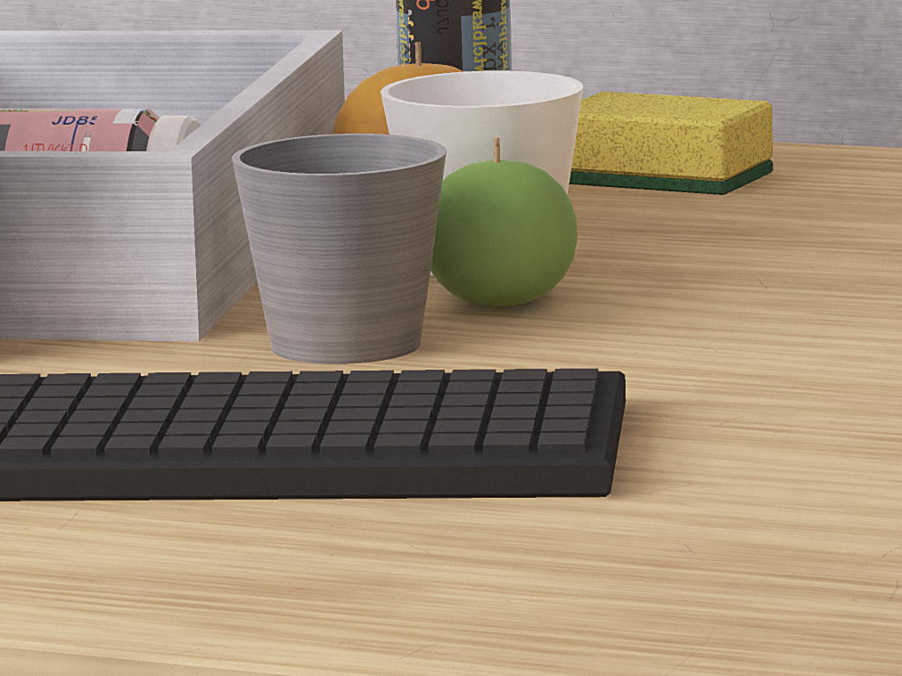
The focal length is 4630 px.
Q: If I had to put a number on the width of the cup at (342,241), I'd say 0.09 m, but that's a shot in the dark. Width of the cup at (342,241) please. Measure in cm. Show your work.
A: Depth ~ 180.9 cm
Opposite edges: (250, 248), (432, 248)
Size in pixels = 432 - 250 = 182 px
Real size = depth * size in pixels / focal length = 180.9 * 182 / 4630 = 7.1 cm
